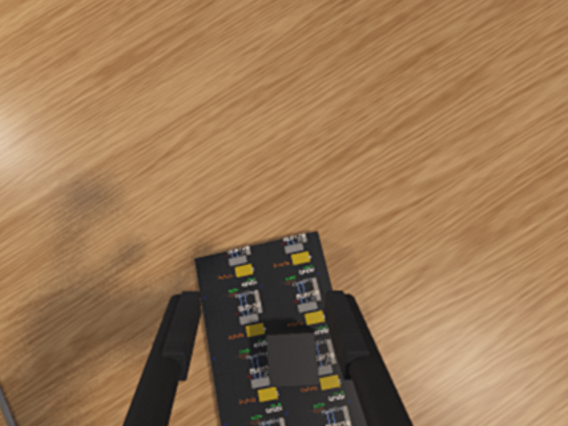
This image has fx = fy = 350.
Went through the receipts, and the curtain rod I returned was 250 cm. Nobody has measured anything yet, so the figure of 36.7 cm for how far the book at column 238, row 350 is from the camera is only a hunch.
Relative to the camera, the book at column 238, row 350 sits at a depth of 30.4 cm.
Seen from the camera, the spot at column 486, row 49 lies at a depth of 37.9 cm.
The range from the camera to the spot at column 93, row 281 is 34 cm.
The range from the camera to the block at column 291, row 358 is 26.5 cm.
